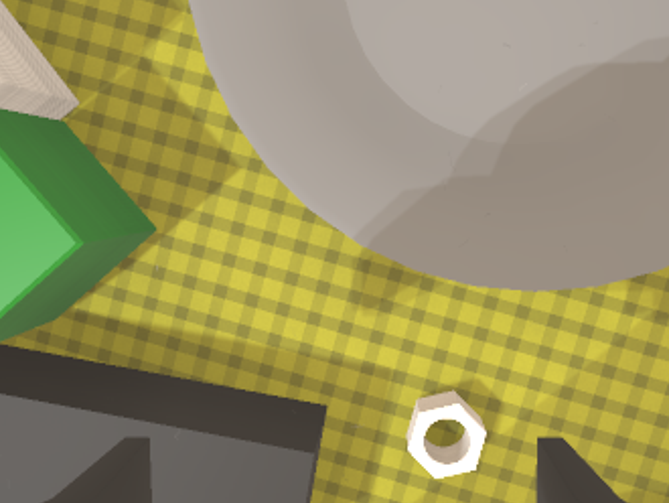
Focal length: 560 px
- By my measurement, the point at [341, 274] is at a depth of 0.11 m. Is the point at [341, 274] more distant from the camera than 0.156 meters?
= No.
